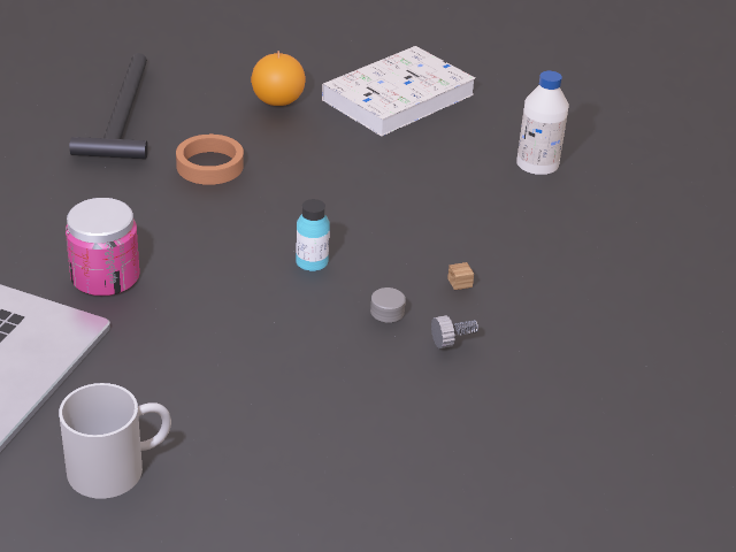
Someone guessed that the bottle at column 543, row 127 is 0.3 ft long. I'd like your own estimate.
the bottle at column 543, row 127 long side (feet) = 0.5
